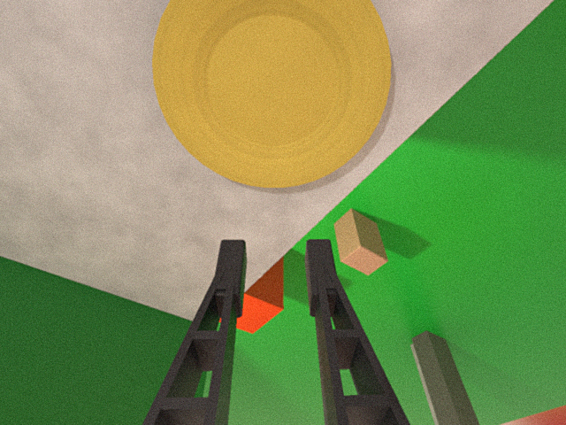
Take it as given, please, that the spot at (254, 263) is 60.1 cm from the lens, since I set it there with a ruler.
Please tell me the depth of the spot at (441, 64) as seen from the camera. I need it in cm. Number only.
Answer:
37.6
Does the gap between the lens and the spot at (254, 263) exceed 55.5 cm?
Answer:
yep
